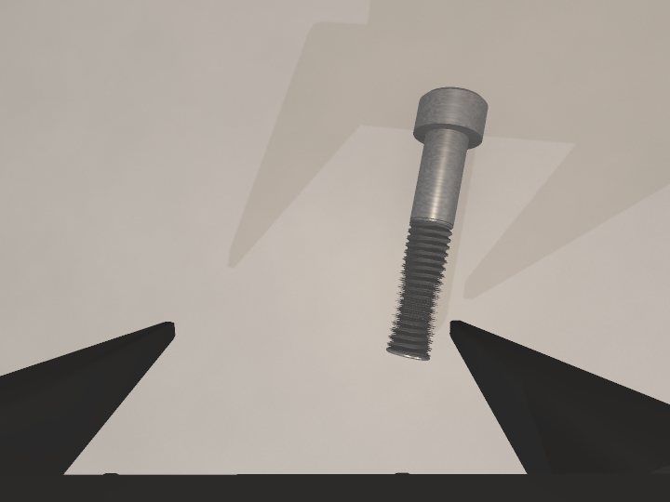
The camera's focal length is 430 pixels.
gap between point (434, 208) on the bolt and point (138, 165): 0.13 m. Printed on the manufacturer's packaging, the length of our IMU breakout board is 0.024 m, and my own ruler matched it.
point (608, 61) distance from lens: 0.167 m
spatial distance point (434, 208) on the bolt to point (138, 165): 0.13 m
